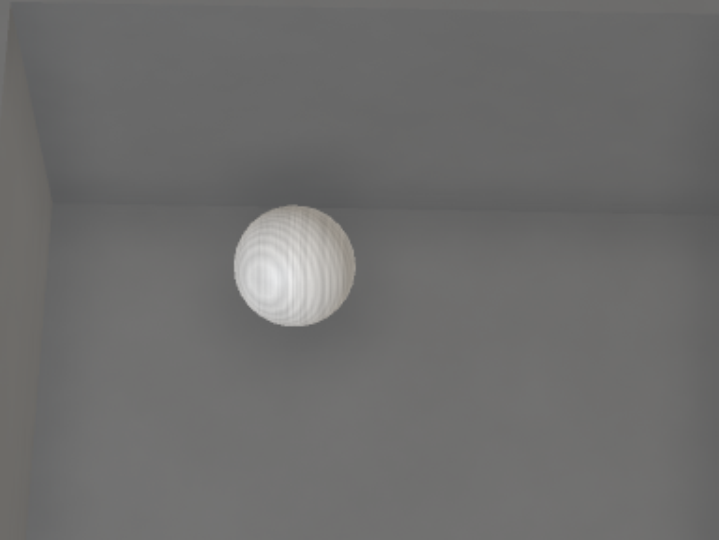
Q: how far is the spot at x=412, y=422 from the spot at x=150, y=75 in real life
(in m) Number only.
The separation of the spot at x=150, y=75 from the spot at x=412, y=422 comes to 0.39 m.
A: 0.39
